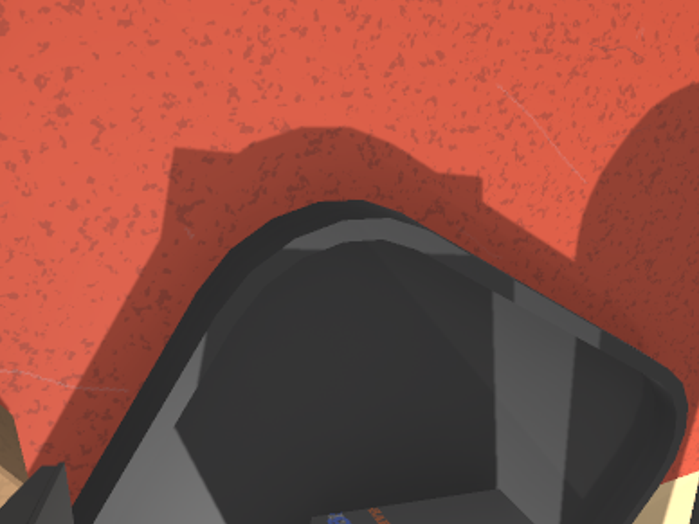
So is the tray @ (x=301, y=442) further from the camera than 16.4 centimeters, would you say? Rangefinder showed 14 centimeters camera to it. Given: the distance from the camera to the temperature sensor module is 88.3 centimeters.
No.
